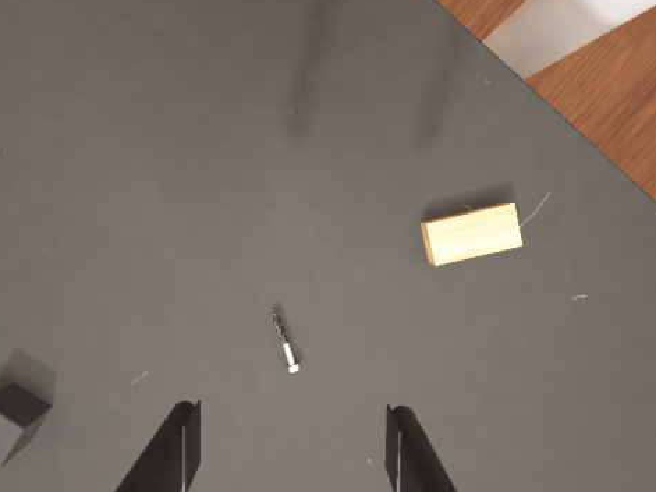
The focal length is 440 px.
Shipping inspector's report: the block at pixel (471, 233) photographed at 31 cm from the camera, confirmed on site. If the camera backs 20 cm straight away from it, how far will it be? 51 cm
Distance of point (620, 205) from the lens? 32.9 cm
